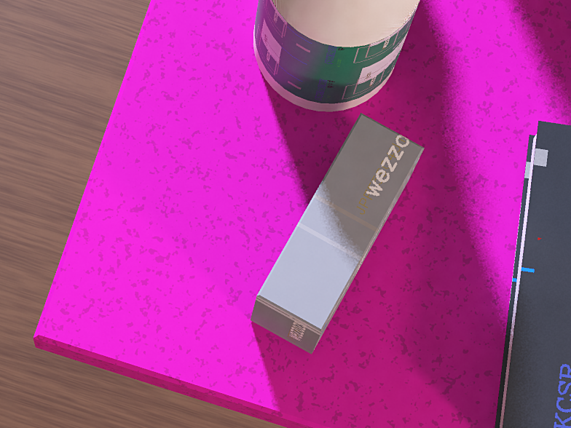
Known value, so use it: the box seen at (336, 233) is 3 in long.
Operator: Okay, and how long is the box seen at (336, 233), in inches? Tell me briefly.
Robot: 3 in.
